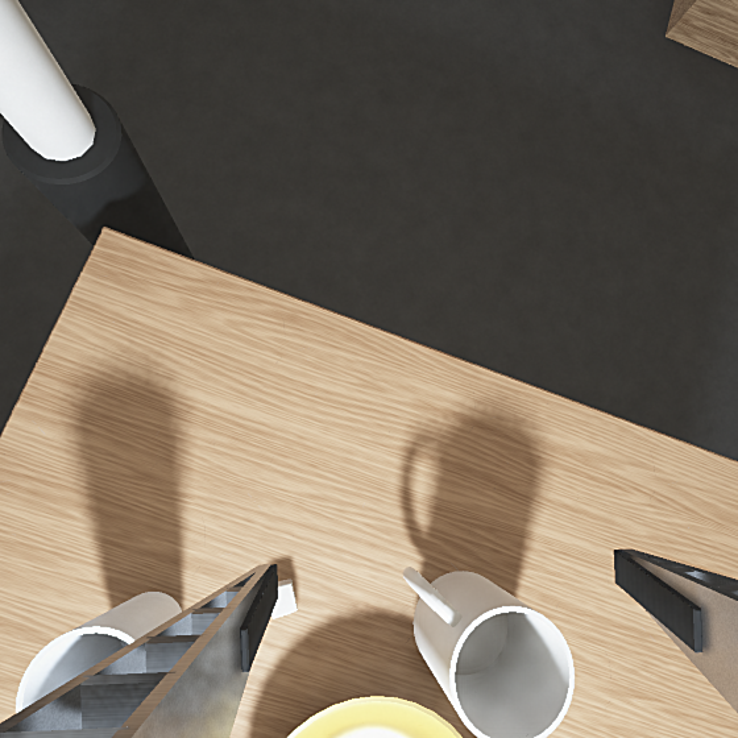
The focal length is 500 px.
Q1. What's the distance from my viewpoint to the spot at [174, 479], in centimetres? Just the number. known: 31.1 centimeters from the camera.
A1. 31.1

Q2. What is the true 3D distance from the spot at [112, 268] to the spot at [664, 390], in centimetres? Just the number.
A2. 98.6

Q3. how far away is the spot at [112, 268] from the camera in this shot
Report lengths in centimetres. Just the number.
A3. 32.8

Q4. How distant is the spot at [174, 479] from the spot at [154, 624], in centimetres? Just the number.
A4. 8.8

